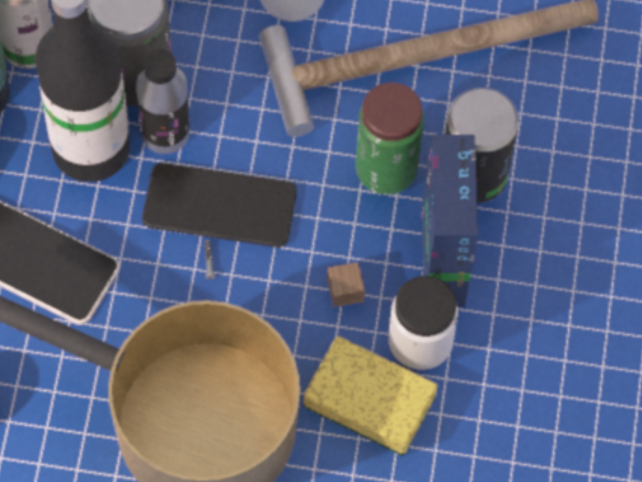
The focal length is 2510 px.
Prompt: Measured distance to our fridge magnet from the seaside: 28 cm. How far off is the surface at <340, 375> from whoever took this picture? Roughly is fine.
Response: 231 cm

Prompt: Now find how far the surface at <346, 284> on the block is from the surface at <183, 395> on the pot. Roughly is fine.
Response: 18 cm

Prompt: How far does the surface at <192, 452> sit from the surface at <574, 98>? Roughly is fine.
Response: 52 cm

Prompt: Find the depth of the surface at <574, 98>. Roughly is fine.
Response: 246 cm

